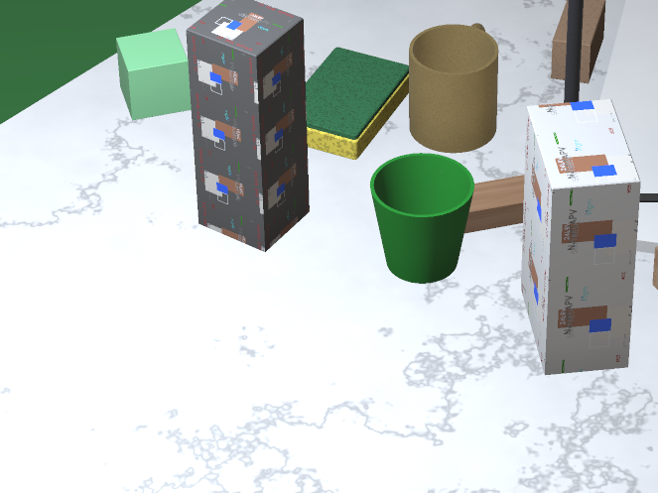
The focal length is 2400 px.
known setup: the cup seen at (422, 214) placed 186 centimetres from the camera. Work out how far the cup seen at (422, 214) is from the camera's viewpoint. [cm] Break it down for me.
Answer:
Distance from the camera = 186.0 cm (given)
No estimate is needed, so the answer is 186.0 cm.
